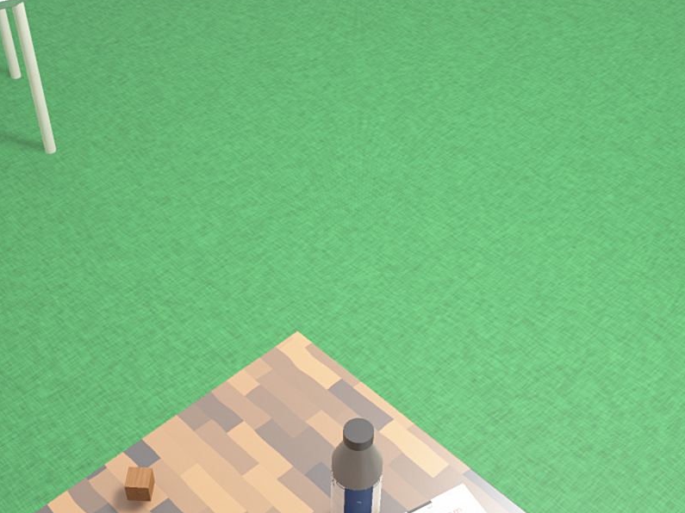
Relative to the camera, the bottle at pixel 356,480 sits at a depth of 1.02 m.
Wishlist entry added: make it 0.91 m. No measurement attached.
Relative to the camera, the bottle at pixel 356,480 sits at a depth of 1.02 m.
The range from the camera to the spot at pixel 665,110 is 2.86 m.
